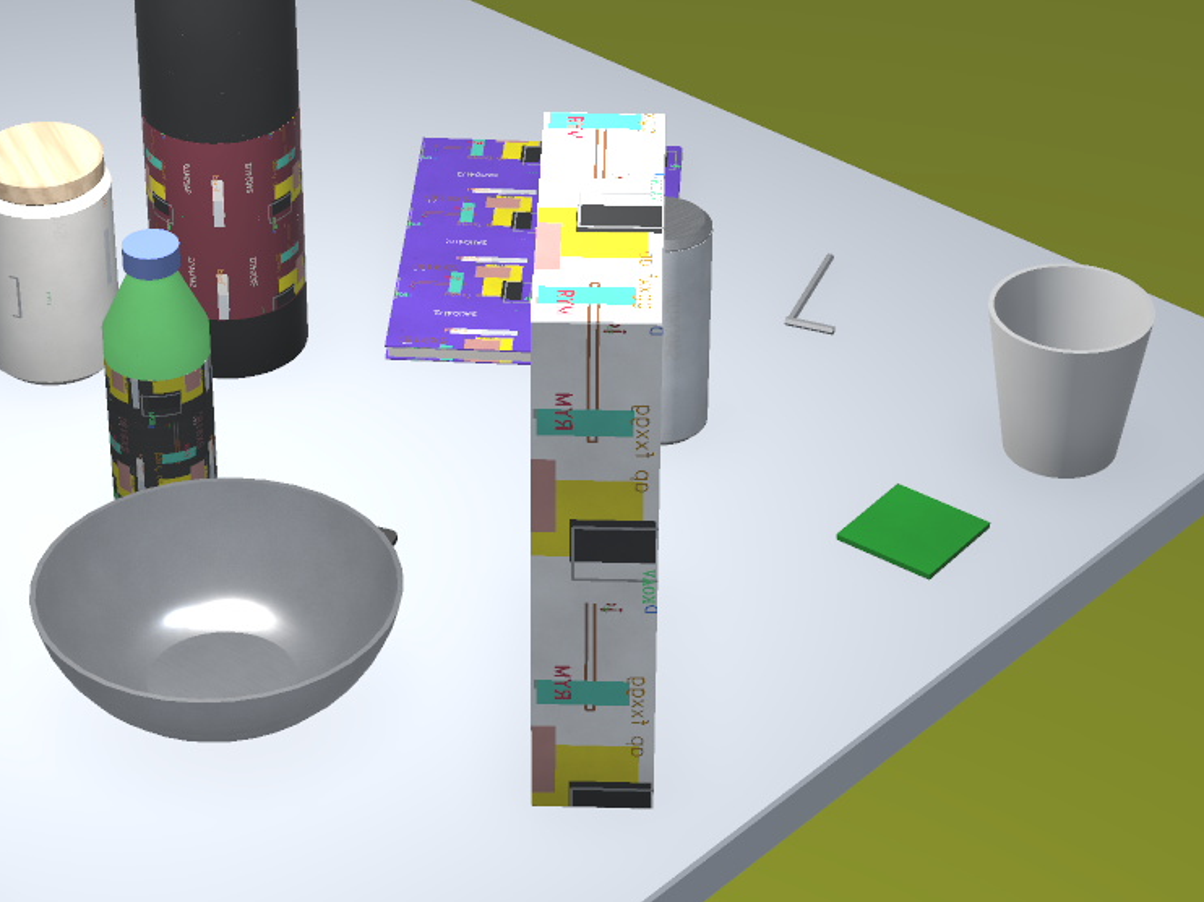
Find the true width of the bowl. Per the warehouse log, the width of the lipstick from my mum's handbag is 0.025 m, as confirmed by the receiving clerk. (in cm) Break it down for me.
Depth ≈ 201.9 cm
Edge pixels: (34, 619), (400, 600)
Size in pixels = √((400 - 34)² + (619 - 600)²) = 366 px
Focal length ≈ 4000 px
True size = depth × size in pixels / focal length = 201.9 × 366 / 4000 = 18.5 cm
